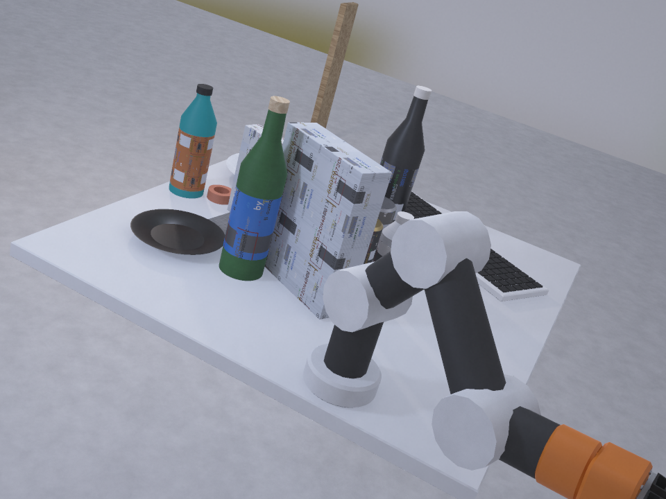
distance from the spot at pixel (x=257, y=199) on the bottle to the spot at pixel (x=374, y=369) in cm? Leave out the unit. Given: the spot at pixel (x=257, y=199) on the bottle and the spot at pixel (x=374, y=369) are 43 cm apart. 43
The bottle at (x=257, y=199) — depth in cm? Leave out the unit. 155.5
